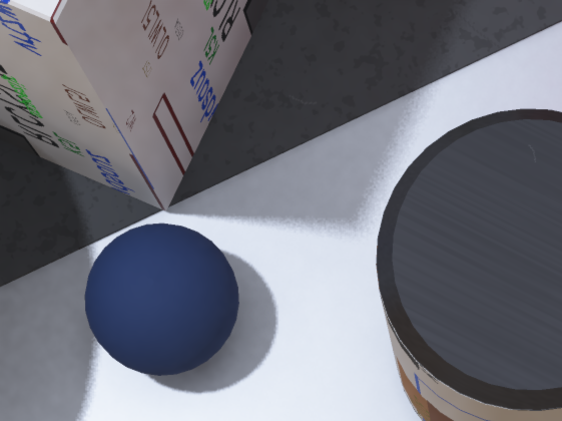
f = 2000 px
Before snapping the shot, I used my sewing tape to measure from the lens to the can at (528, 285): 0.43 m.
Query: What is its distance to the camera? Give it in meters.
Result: 0.43 m.
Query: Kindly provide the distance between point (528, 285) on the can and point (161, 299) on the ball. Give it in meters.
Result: 0.109 m.
